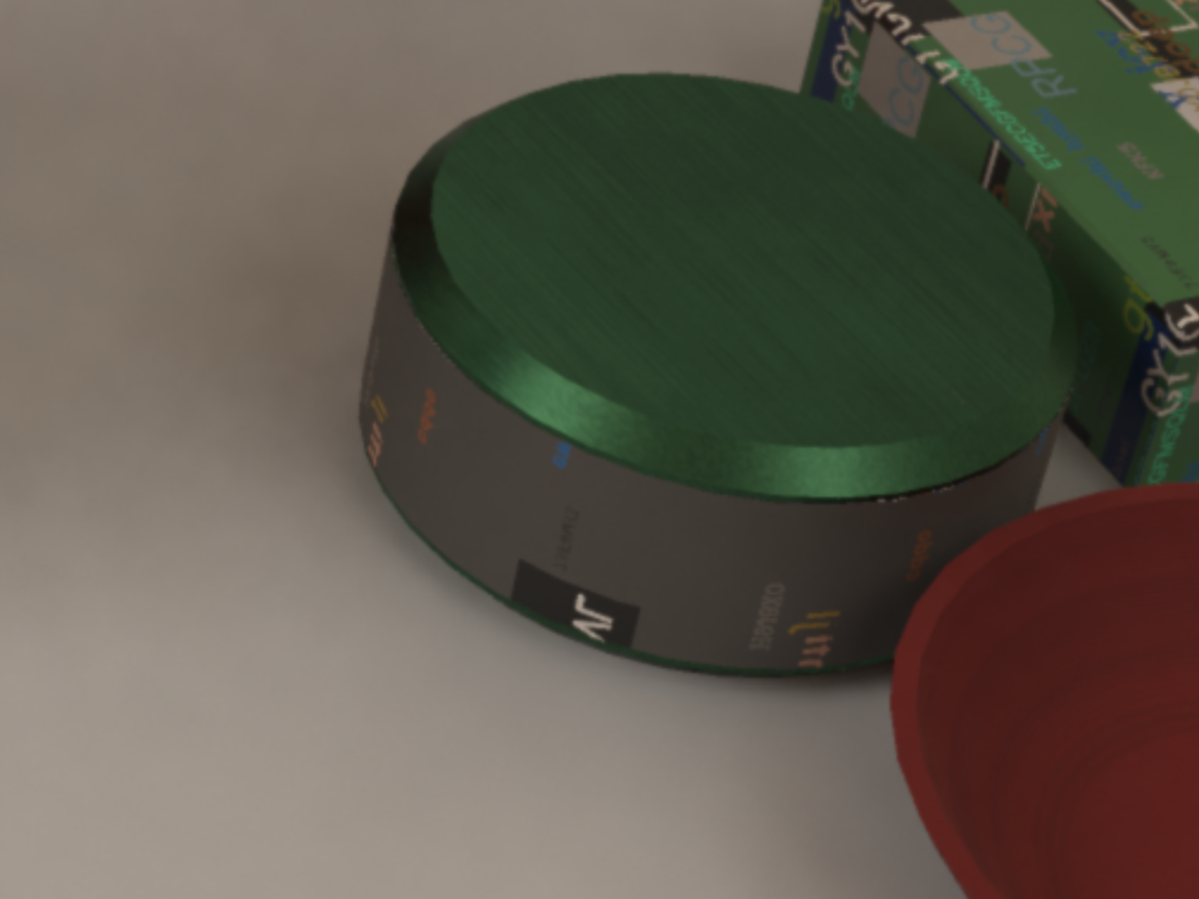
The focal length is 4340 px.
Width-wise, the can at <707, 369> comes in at 0.08 m.
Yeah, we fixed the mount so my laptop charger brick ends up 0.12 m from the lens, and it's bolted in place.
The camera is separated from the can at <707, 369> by 0.5 m.
